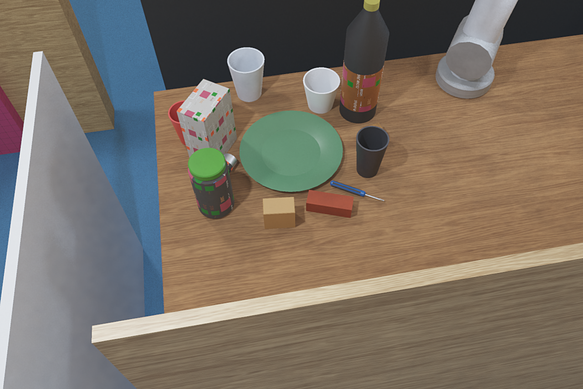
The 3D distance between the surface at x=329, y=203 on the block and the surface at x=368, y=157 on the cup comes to 13cm.
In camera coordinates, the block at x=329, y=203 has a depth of 111cm.
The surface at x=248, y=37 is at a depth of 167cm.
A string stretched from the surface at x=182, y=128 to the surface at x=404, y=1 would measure 88cm.
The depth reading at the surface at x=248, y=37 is 167cm.
